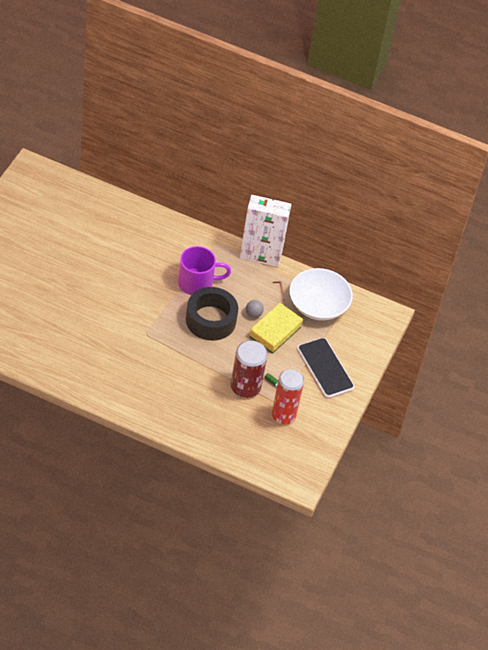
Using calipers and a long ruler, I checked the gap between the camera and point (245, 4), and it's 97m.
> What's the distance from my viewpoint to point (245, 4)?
Roughly 5.75m. The 97m figure must have the wrong number or unit.
